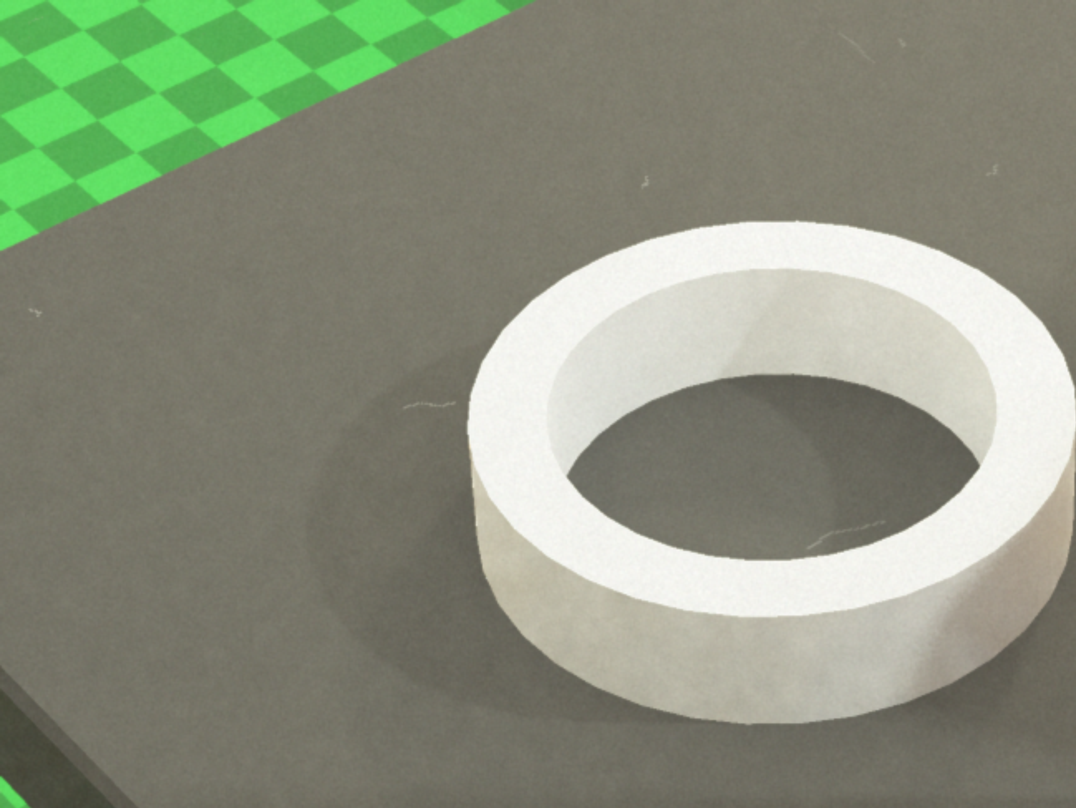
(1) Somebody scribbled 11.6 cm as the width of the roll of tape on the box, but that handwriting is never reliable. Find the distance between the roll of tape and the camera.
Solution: The depth of the roll of tape is 70.1 cm.
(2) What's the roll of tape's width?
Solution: Width-wise, the roll of tape comes in at 10 cm.
